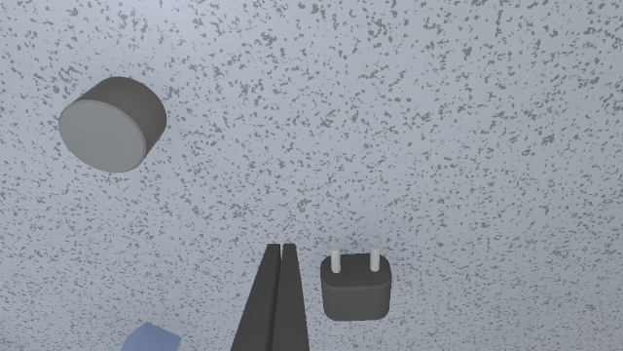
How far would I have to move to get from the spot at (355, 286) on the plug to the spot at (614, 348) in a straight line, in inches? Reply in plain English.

Just about 8 inches.

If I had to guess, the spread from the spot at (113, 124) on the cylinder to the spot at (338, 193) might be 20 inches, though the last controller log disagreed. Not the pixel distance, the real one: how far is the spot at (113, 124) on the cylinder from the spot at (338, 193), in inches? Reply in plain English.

Roughly 4 inches.

